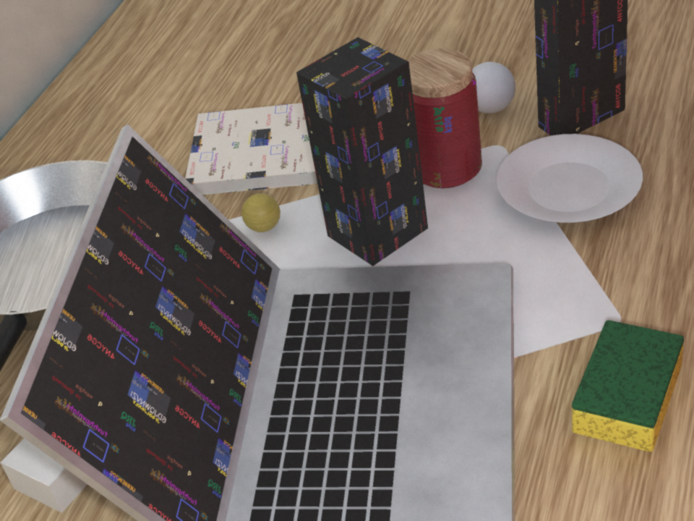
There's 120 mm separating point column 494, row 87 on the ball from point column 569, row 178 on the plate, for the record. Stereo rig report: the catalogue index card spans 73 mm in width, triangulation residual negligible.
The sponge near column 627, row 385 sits 784 mm from the camera.
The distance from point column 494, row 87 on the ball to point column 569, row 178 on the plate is 120 mm.
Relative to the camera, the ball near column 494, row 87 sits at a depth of 1059 mm.
